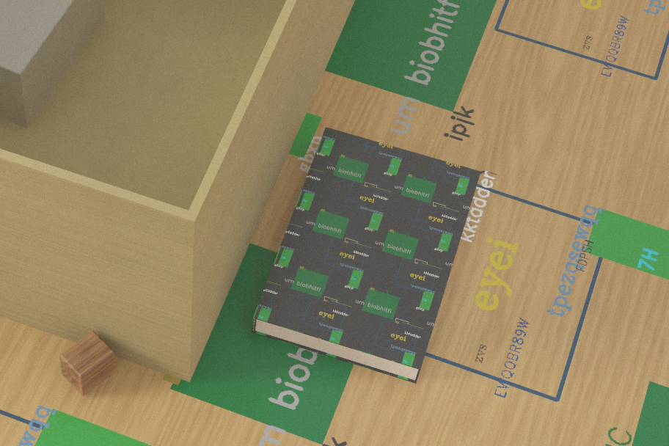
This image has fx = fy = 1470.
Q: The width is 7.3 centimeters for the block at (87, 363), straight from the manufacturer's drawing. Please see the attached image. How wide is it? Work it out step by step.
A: True span ≈ 7.3 cm, as given
Answer: 7.3 cm
